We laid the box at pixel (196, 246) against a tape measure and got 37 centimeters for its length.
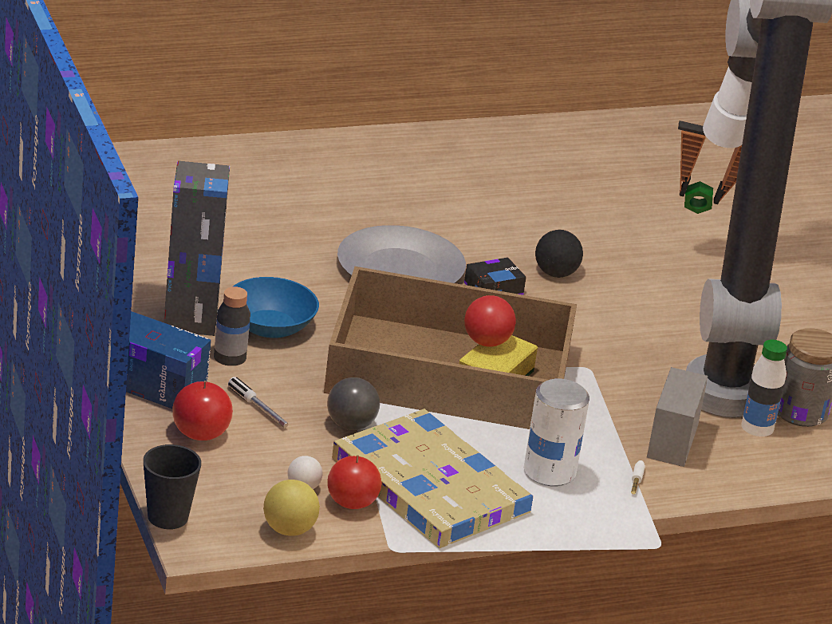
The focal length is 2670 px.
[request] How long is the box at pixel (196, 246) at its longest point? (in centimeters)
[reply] 37 centimeters
